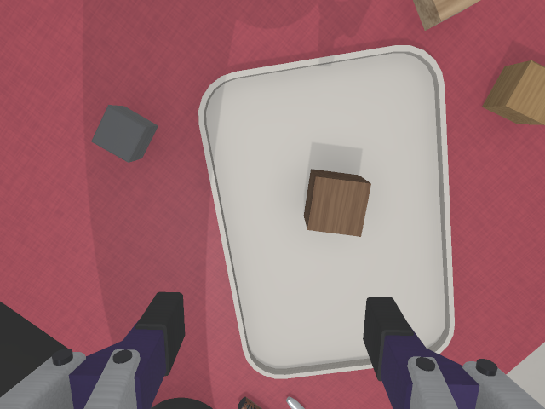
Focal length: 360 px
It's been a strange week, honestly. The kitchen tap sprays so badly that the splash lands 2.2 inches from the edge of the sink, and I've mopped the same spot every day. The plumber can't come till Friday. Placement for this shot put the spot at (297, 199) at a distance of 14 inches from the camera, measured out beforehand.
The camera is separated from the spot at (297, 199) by 14 inches.
